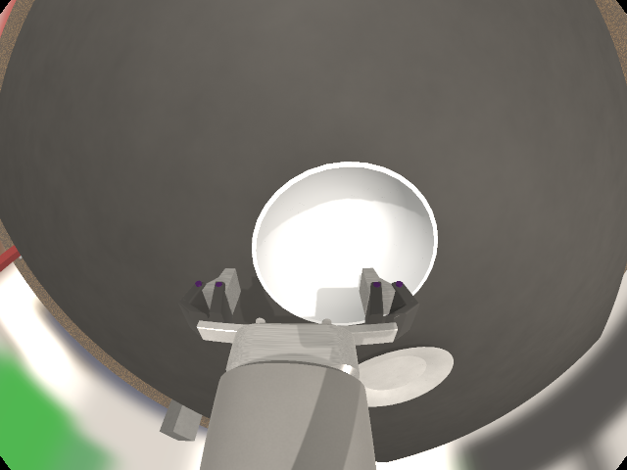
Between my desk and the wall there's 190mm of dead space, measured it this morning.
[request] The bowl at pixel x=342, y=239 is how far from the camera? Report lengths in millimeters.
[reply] 199mm
